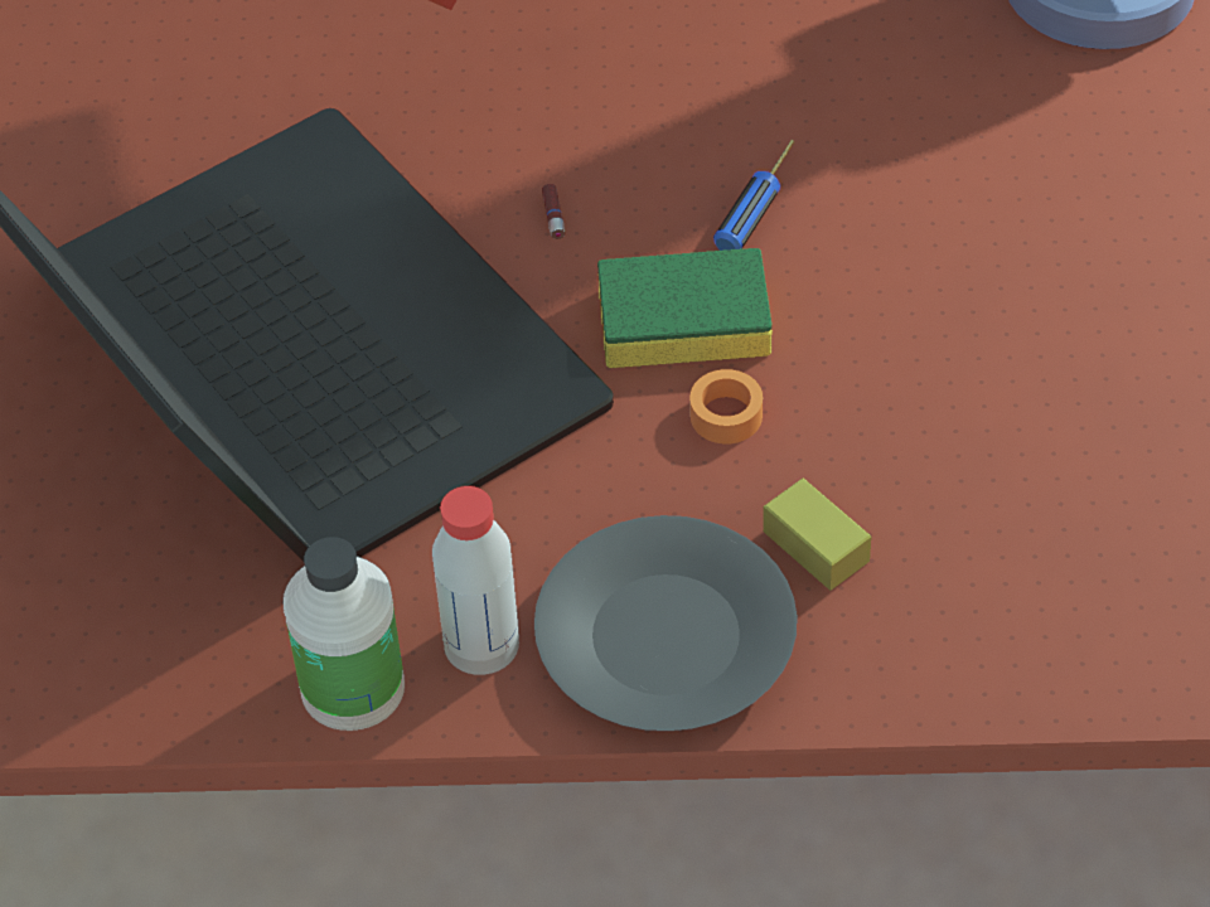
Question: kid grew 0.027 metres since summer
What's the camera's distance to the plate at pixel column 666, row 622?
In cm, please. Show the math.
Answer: Physical size ≈ 16.0 cm
Endpoints: (535, 622), (795, 622)
Apparent size = 795 − 535 = 260 px
Focal length ≈ 2890 px
Depth = focal length × physical size ÷ apparent size = 2890 × 16.0 ÷ 260 = 177.8 cm
